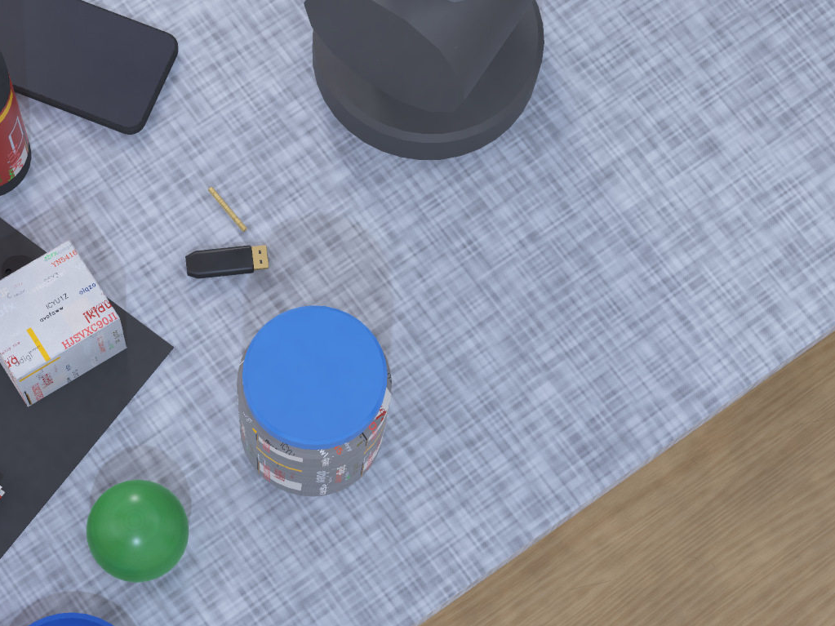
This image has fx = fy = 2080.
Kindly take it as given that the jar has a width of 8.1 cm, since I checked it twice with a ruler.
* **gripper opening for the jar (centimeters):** 8.1
